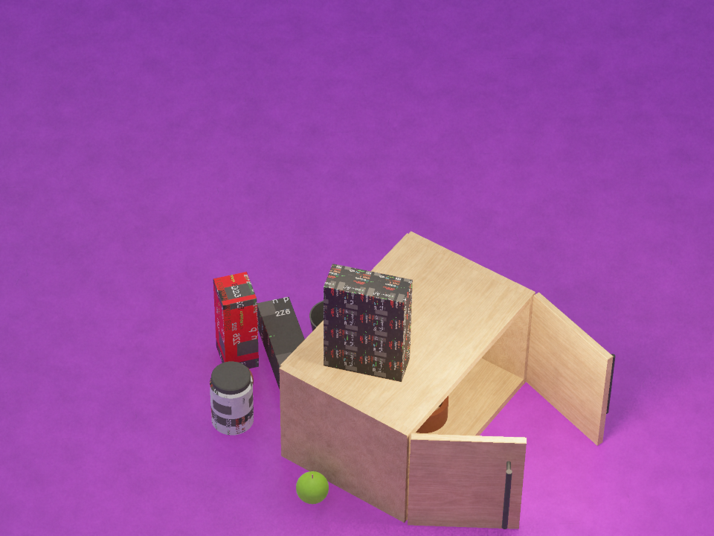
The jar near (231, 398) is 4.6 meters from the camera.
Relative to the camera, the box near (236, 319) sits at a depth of 4.7 meters.
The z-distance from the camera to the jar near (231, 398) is 4.6 meters.
